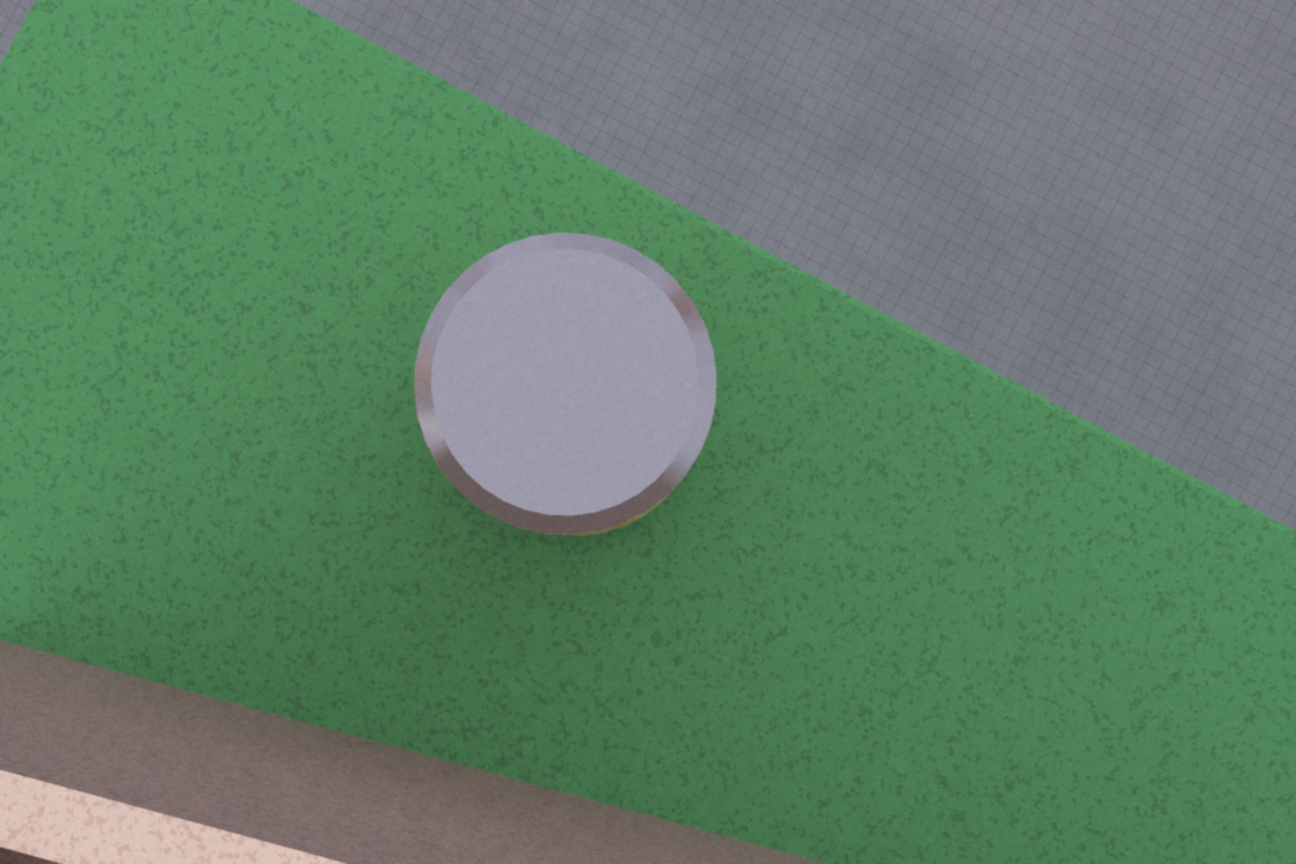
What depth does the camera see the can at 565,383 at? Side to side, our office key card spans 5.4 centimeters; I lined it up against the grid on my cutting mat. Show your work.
Real span: about 6.5 cm
Edges: (426, 326), (704, 440)
Apparent span = sqrt((704 - 426)^2 + (440 - 326)^2) = 300 px
Focal length: about 2570 px
Distance from the camera = focal length * real span / apparent span = 2570 * 6.5 / 300 = 55.7 cm
